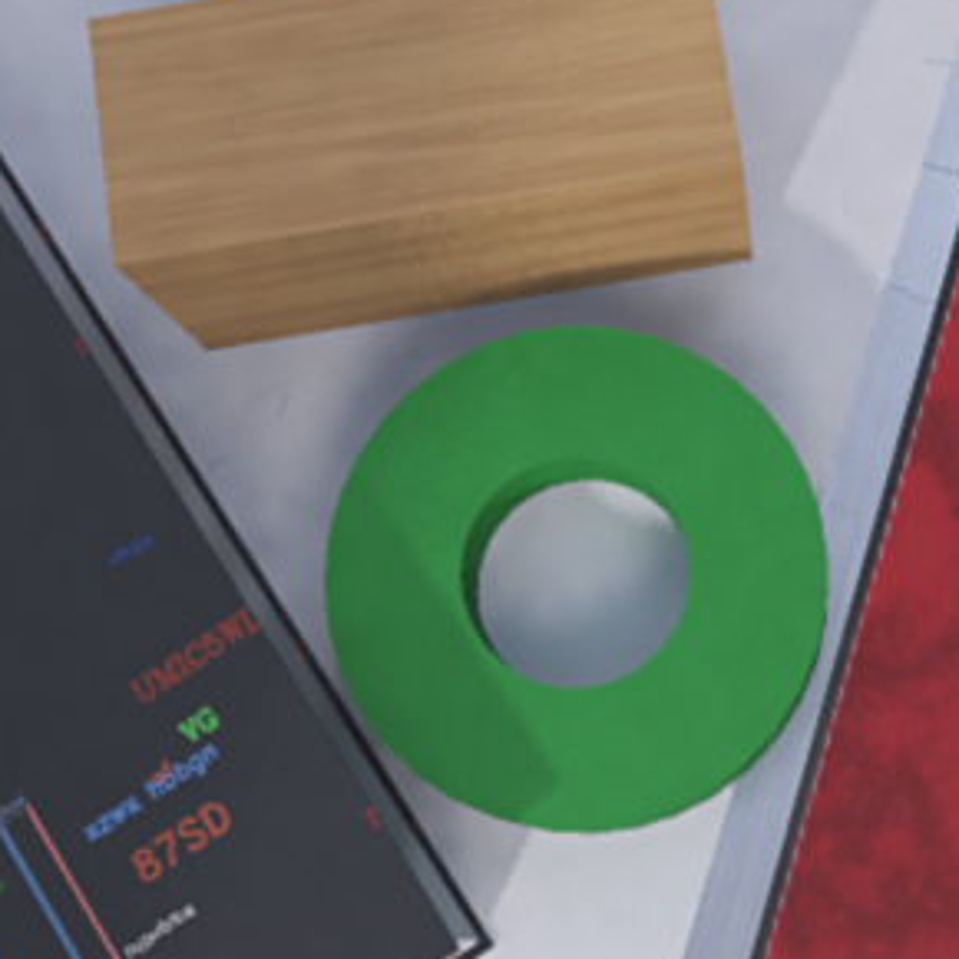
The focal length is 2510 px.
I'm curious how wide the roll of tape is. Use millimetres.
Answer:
69 mm
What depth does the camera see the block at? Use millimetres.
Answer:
330 mm
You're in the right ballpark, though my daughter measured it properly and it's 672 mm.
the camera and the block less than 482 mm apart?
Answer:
nope
